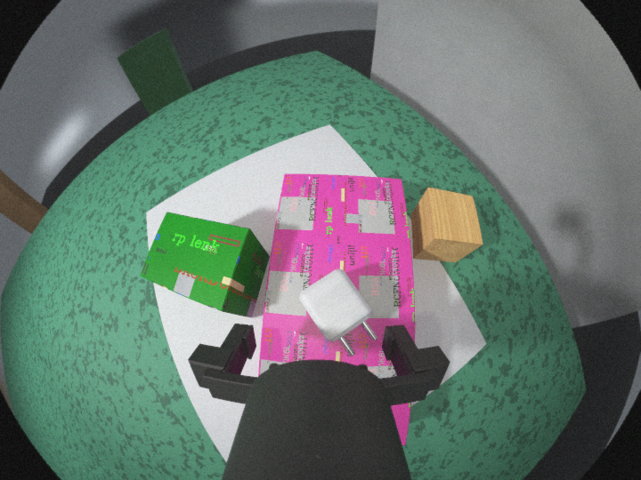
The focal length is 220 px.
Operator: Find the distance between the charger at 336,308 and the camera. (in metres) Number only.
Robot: 0.138
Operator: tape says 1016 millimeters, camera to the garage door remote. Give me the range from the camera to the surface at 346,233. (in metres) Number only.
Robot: 0.187
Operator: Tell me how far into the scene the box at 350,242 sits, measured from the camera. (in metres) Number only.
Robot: 0.183
